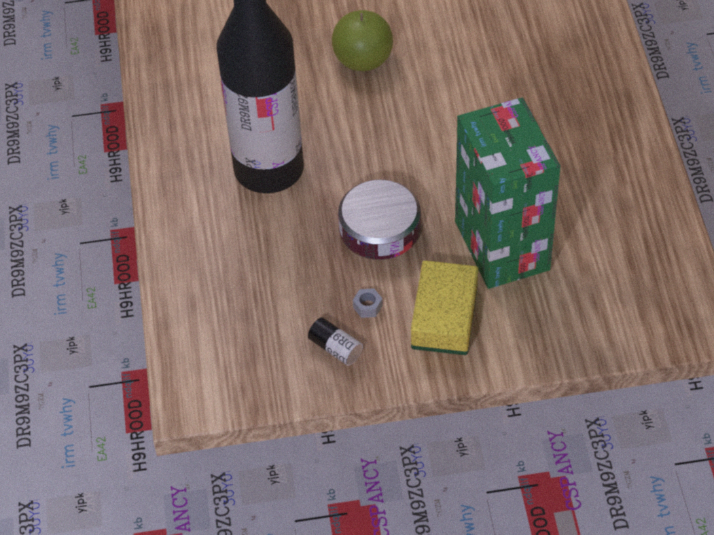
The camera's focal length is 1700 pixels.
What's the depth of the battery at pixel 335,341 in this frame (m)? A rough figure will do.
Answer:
1.7
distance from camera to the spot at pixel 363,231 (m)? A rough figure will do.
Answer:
1.7
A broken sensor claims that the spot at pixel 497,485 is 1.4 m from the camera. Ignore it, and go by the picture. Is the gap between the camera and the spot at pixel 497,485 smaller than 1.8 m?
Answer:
no
